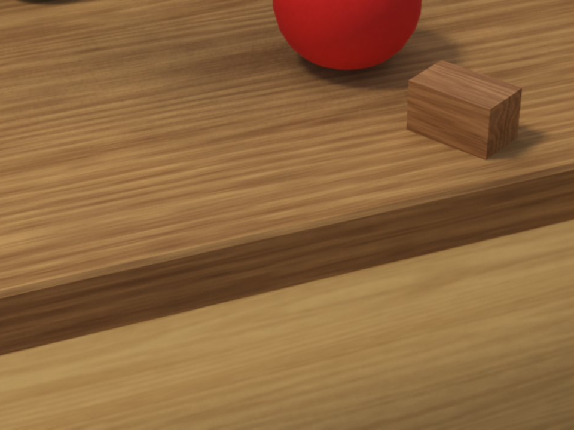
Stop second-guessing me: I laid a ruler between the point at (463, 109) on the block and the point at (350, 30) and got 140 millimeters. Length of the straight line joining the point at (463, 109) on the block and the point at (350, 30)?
140 millimeters
